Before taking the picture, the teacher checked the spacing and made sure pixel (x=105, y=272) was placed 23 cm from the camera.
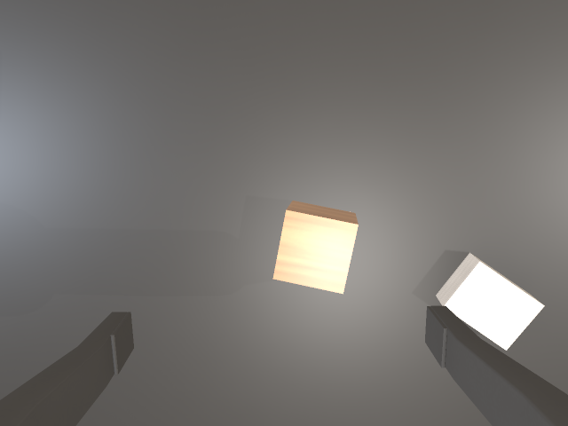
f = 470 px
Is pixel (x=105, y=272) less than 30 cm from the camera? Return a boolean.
True

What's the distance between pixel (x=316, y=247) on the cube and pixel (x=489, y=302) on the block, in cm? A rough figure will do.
Approx. 8 cm.

